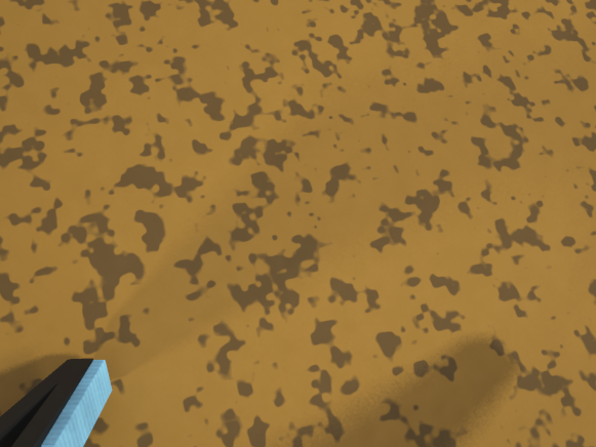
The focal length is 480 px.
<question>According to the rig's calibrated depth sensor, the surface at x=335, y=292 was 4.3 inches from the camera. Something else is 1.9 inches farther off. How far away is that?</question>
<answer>6.2 inches</answer>
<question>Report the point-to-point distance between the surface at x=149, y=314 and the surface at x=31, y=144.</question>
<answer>~2 inches</answer>
